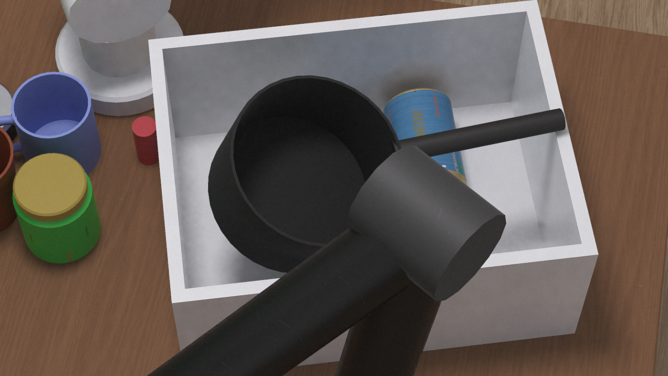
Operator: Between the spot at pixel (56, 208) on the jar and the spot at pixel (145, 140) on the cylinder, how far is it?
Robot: 0.15m
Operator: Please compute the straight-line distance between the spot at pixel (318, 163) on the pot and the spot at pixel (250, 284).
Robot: 0.17m
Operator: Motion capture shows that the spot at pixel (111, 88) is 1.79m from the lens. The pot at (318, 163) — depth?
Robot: 1.62m
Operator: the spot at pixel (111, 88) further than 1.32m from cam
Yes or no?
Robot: Yes
